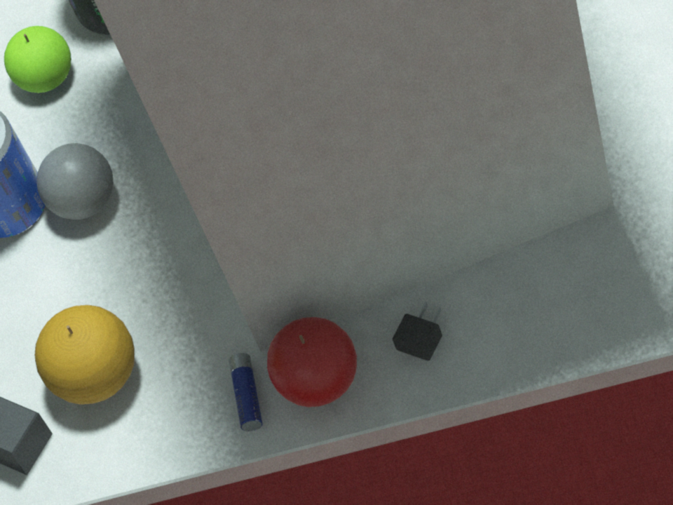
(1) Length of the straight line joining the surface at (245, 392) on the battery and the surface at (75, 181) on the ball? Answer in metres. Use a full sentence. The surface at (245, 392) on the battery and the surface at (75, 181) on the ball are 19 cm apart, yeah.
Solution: A straight line from the surface at (245, 392) on the battery to the surface at (75, 181) on the ball would be 0.19 m long.
